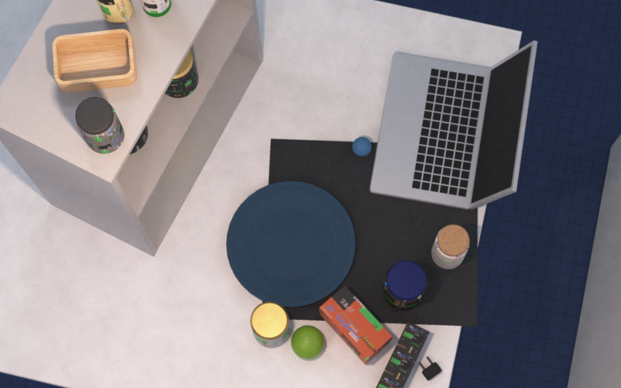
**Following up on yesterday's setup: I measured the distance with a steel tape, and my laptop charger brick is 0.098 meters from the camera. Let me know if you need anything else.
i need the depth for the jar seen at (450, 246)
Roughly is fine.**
It's 2.5 meters away.

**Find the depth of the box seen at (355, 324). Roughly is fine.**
I'd estimate 2.5 meters.

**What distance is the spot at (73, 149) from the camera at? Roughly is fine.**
It's about 2.1 meters away.

